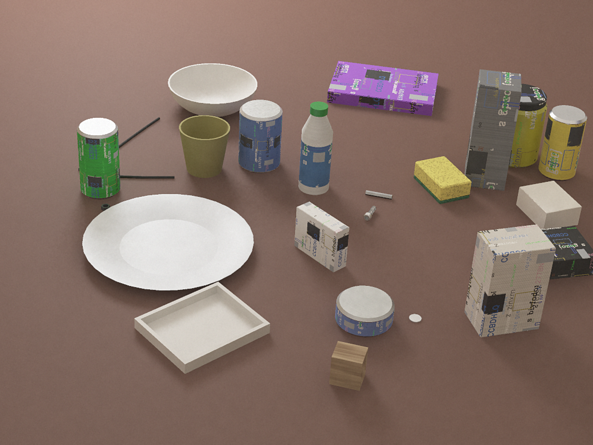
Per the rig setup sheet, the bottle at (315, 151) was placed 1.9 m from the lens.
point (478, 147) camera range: 1.95 m
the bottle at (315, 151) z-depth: 1.9 m
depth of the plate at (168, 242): 1.8 m
